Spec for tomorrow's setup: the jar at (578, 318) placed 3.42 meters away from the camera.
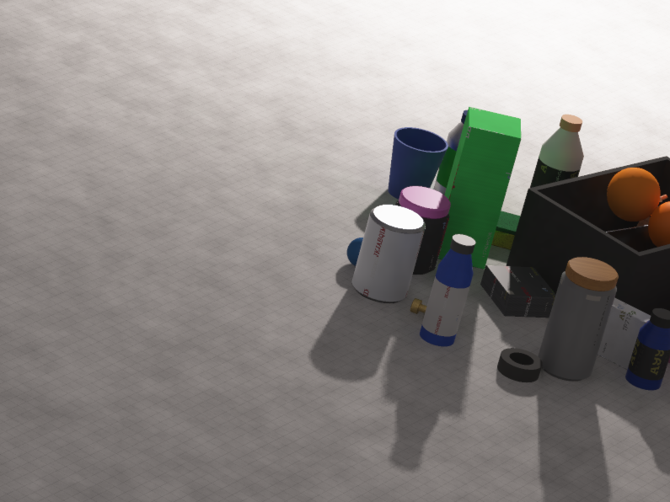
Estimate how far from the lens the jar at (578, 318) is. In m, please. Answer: 4.36
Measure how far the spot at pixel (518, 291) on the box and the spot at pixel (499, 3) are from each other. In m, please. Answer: 1.12
